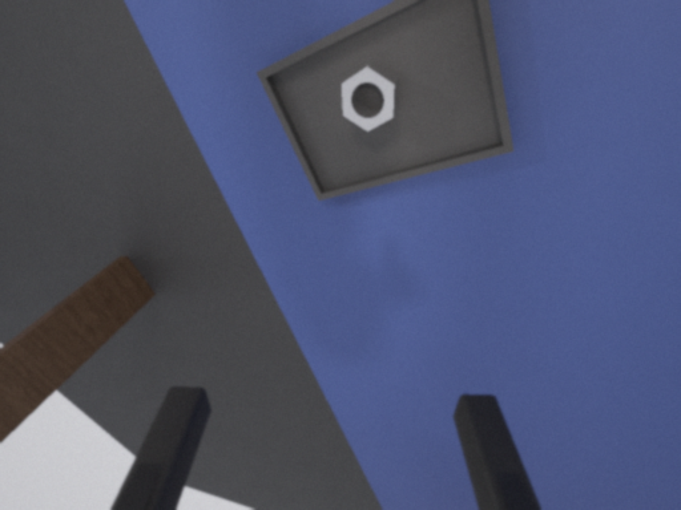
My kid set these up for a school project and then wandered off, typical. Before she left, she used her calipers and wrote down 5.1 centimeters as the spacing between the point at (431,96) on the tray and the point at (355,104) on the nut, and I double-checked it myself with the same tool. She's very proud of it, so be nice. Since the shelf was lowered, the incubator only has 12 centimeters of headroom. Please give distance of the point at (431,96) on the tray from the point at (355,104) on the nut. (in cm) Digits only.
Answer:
5.1
